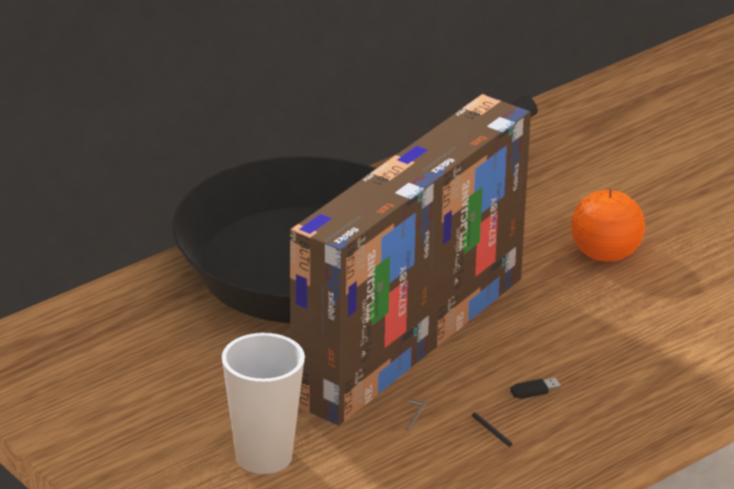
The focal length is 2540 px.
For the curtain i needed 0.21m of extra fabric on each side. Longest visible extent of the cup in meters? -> It comes to about 0.11m.
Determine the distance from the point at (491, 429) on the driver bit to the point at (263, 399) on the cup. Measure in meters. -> I get 0.22m.
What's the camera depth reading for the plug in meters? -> 2.17m from the camera.
